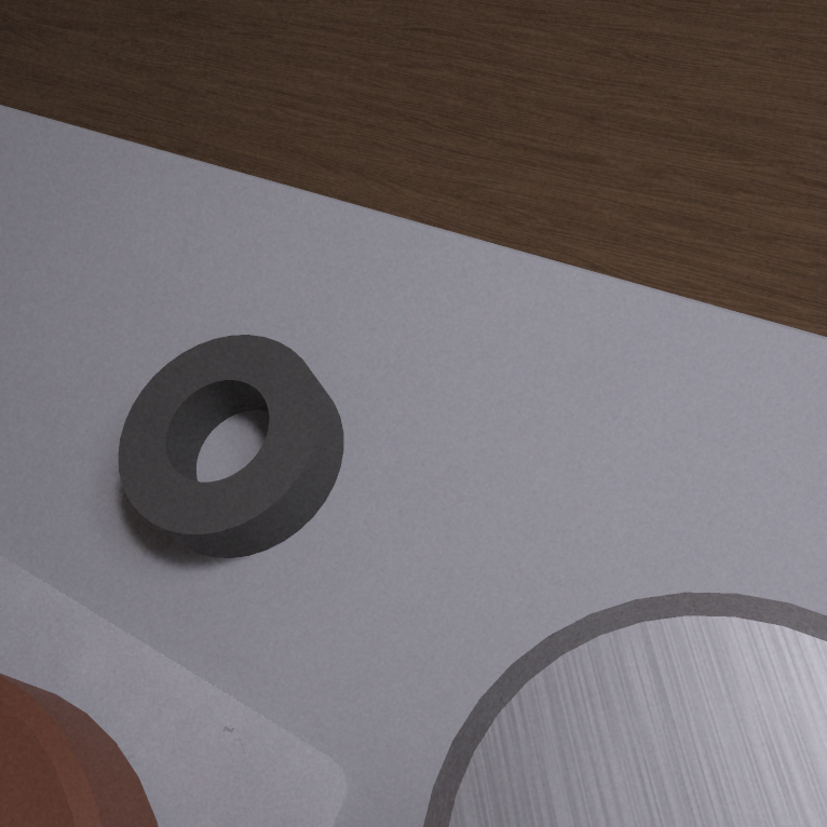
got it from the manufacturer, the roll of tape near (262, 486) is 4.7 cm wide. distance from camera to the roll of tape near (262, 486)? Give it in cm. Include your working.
True size = 4.7 cm (given)
Endpoints: (150, 522), (312, 374)
Size in pixels = sqrt((312 - 150)^2 + (522 - 374)^2) = 219 px
Focal length: about 980 px
Distance = focal length * true size / size in pixels = 980 * 4.7 / 219 = 21.0 cm
